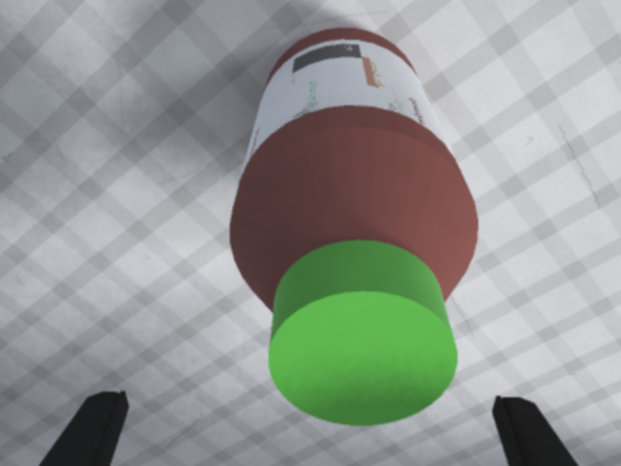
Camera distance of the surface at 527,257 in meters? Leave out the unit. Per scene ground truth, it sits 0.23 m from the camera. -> 0.23
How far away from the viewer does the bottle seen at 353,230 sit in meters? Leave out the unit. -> 0.101
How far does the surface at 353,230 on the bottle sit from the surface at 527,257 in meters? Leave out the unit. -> 0.153
